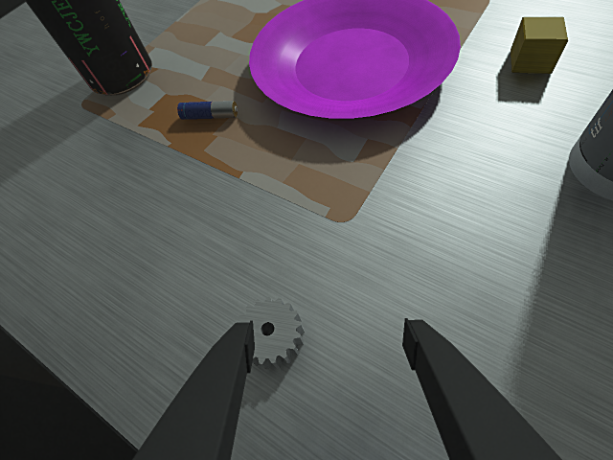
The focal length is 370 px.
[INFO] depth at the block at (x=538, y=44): 29 centimetres
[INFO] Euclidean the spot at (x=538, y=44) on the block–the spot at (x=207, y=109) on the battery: 26.9 centimetres
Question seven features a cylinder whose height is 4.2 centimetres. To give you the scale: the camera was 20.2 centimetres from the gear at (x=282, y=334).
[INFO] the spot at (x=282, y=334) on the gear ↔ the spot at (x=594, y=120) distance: 22.6 centimetres
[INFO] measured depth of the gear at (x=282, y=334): 20.2 centimetres
